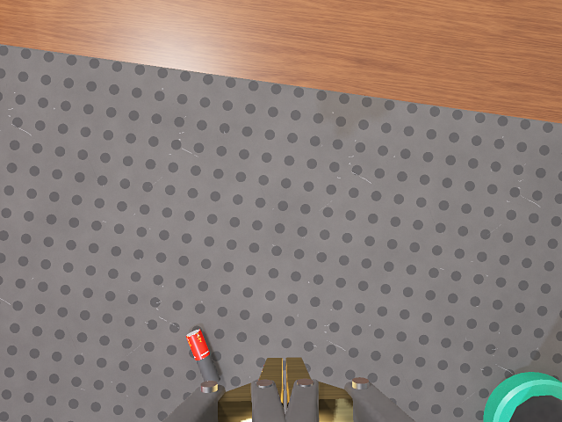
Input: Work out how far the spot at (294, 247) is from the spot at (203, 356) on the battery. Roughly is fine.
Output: 13 cm.
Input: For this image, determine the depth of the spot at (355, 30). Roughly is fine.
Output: 101 cm.
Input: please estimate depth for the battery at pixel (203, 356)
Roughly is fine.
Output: 39 cm.
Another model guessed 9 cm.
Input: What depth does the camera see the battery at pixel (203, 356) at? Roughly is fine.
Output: 39 cm.
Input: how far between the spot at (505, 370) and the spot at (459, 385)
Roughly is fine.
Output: 5 cm.
